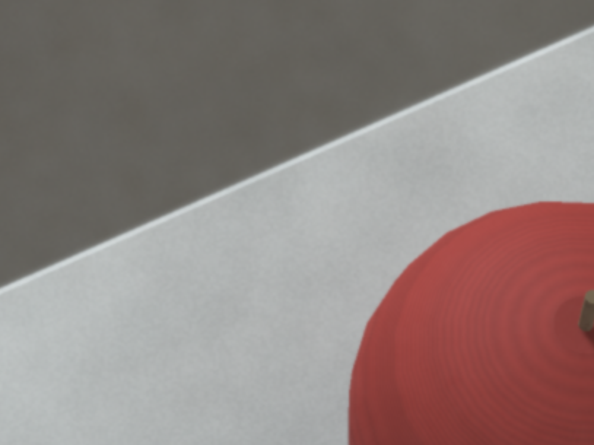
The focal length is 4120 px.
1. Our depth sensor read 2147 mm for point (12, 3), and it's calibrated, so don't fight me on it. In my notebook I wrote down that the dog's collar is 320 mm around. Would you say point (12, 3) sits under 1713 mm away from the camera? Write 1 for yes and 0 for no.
0
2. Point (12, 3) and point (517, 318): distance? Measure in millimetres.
1252 mm.
